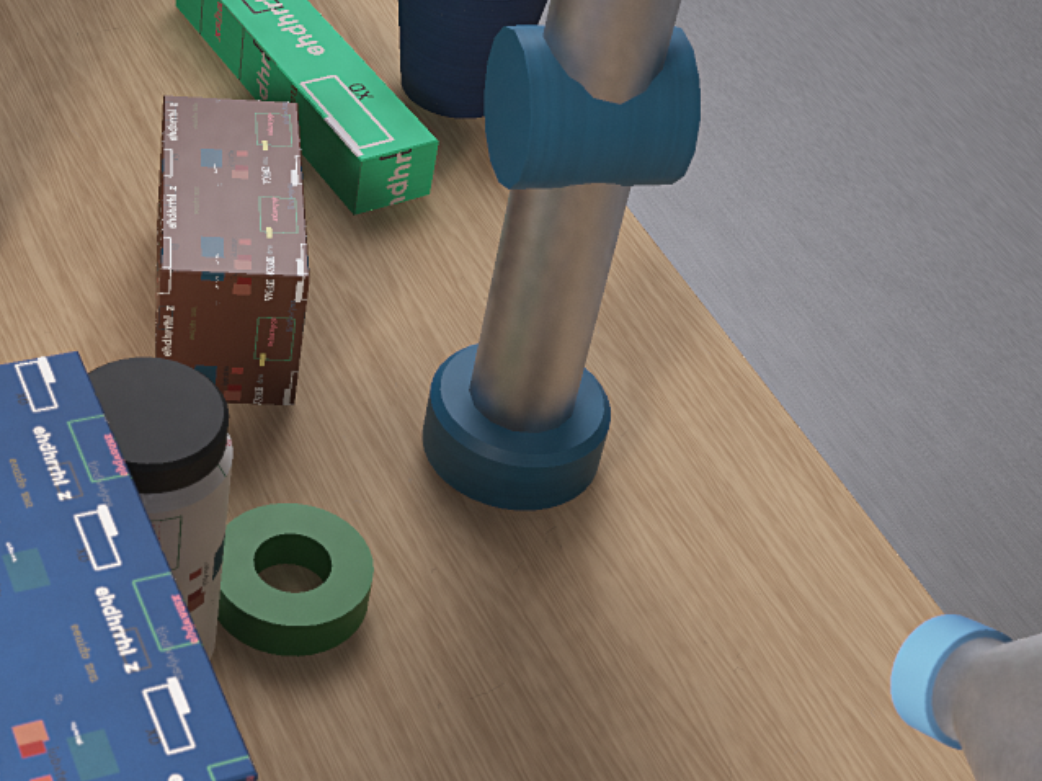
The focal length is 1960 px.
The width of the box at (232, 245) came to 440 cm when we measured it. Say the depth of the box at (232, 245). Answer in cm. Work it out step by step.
440 cm can't be right, so I'll go by the picture.
Physical size ≈ 6.5 cm
Edges: (156, 248), (308, 251)
Size in pixels = √((308 − 156)² + (251 − 248)²) = 152 px
Distance from the camera = focal length × physical size ÷ size in pixels = 1960 × 6.5 ÷ 152 = 83.8 cm
